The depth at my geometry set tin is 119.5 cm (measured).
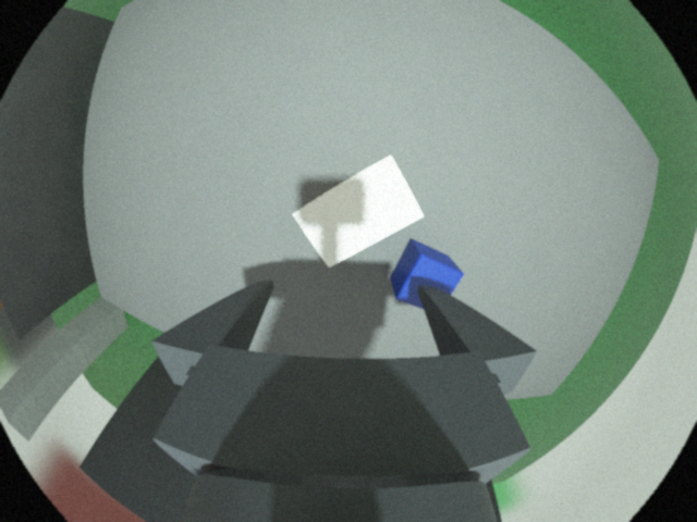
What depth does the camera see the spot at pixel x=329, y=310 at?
About 23.9 cm.
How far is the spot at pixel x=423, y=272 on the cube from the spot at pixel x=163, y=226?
I get 27.2 cm.
